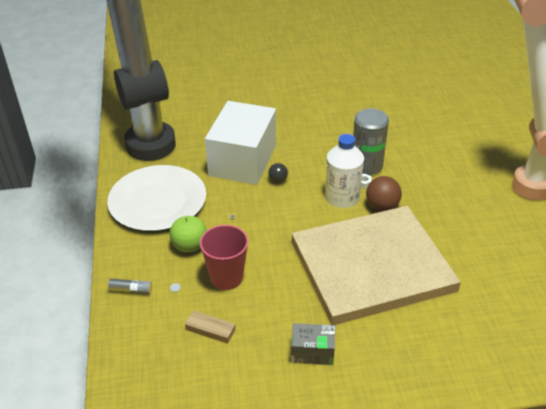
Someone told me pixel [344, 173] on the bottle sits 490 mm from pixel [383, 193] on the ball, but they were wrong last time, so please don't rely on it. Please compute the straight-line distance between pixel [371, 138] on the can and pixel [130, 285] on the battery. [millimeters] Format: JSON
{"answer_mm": 528}

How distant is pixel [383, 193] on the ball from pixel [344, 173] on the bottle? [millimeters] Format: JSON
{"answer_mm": 81}

